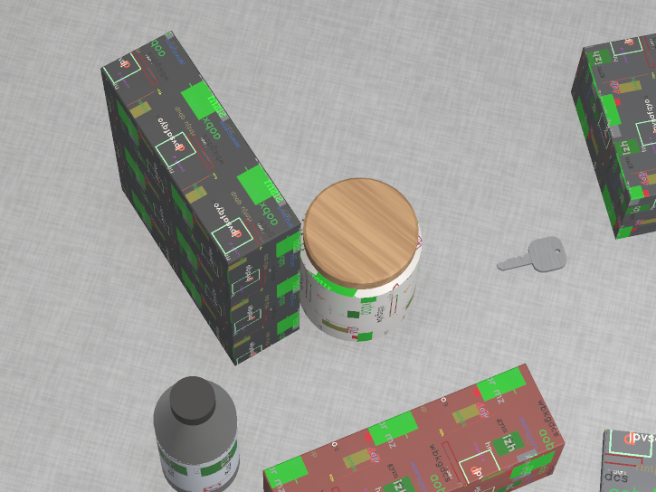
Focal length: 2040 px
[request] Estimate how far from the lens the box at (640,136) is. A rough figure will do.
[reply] ~149 centimetres
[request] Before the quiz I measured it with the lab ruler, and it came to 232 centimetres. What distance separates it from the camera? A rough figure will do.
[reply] 232 centimetres
